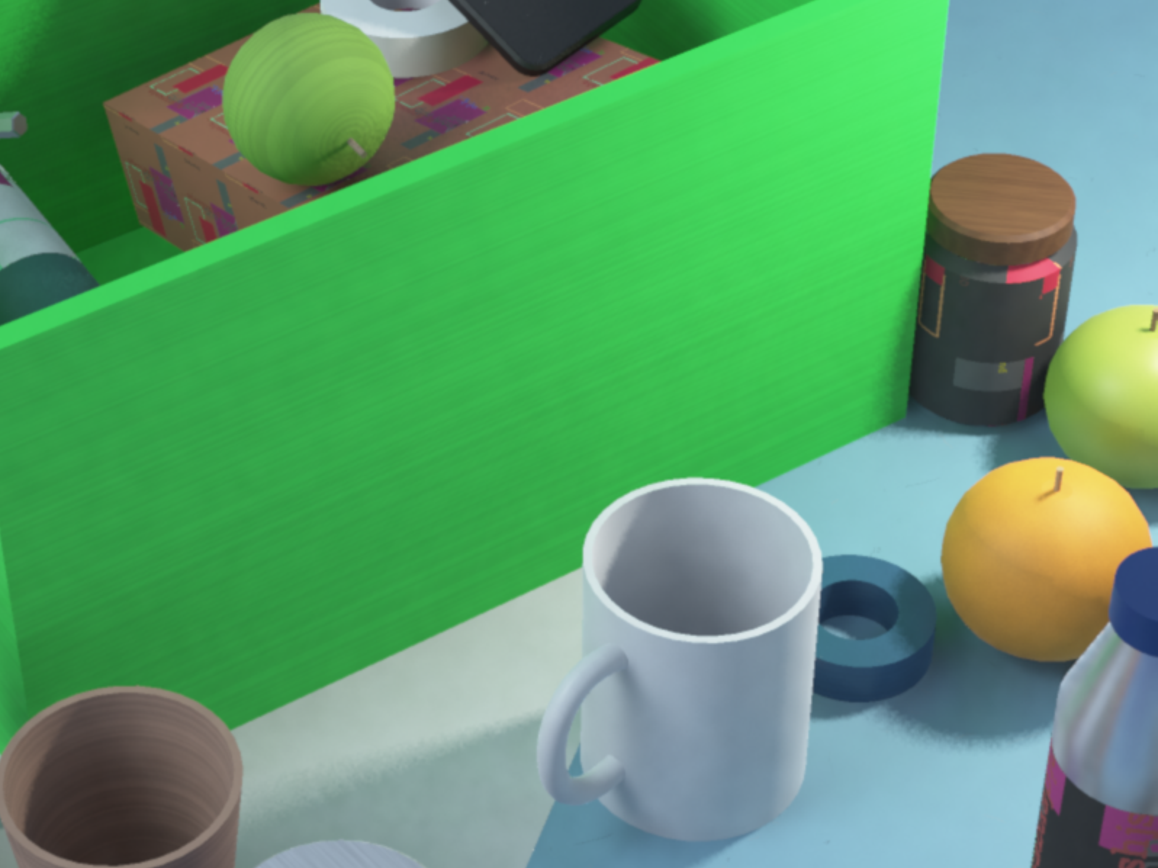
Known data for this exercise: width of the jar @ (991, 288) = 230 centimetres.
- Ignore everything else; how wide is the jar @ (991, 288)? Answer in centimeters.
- Roughly 5.8 centimetres. The 230 centimetres figure must have the wrong number or unit.
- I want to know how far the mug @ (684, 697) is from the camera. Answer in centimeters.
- about 104.1 centimetres
